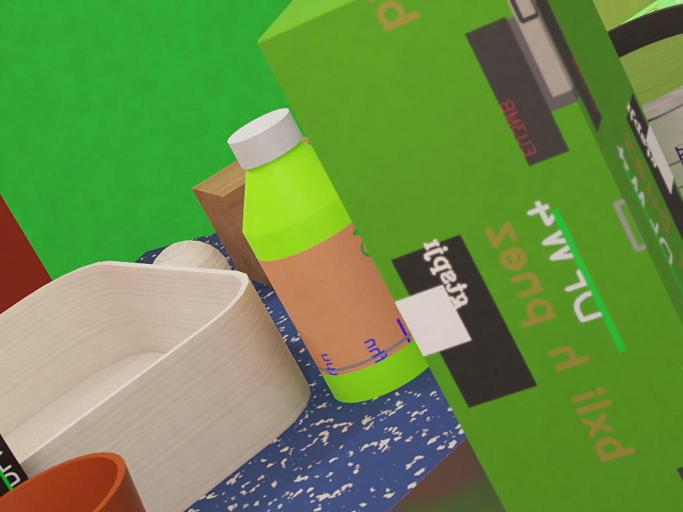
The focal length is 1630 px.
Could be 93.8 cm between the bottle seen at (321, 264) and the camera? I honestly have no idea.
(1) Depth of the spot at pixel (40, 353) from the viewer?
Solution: Close to 91.6 cm.
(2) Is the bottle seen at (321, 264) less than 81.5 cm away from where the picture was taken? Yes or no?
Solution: yes
